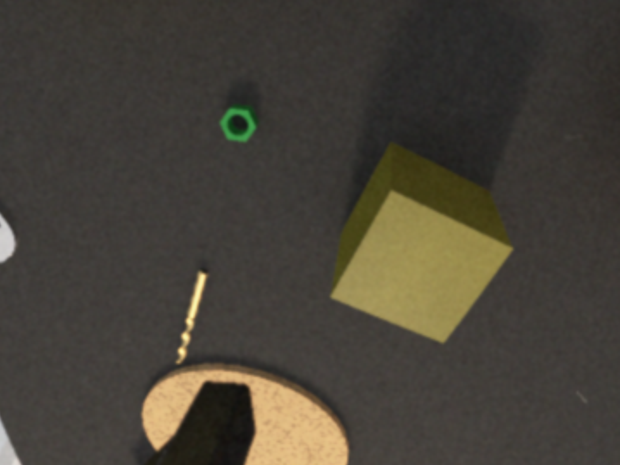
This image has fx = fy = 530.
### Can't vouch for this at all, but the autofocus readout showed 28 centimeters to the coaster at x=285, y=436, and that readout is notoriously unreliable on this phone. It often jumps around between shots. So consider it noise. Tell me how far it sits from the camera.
22.2 centimeters

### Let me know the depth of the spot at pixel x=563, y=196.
15.5 centimeters

